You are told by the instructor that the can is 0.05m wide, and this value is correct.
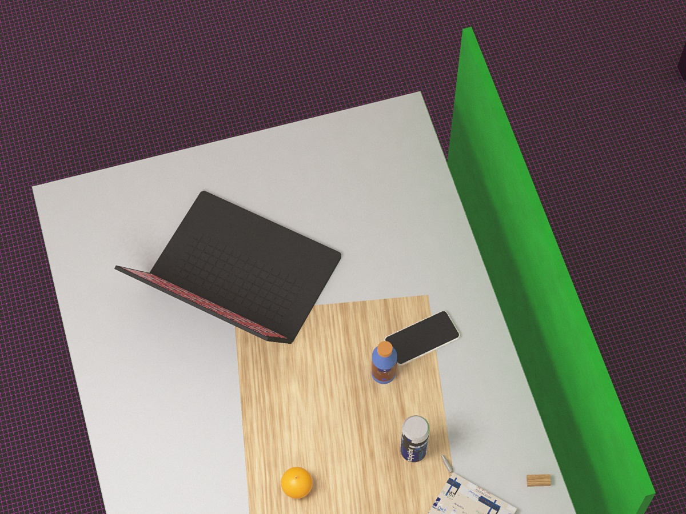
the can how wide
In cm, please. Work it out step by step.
Physical span = 5.0 cm (as stated)
No estimate is needed, so the answer is 5.0 cm.
